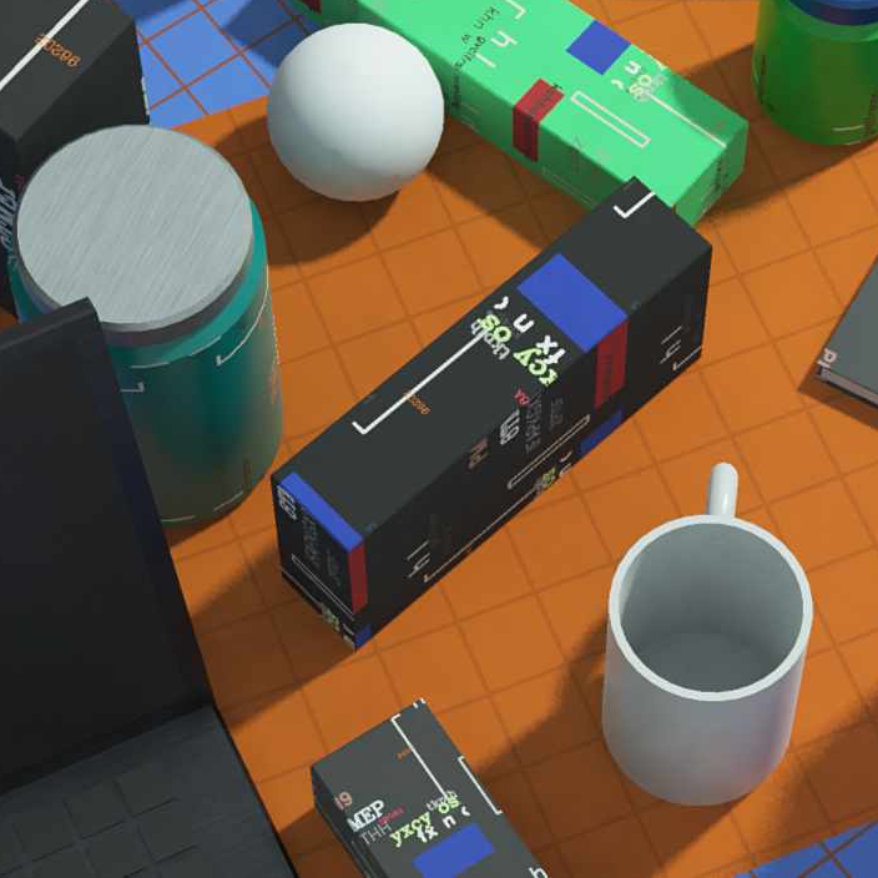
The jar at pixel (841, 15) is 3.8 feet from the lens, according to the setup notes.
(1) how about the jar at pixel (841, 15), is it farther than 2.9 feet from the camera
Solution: yep
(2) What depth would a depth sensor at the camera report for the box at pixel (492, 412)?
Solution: about 3.6 feet
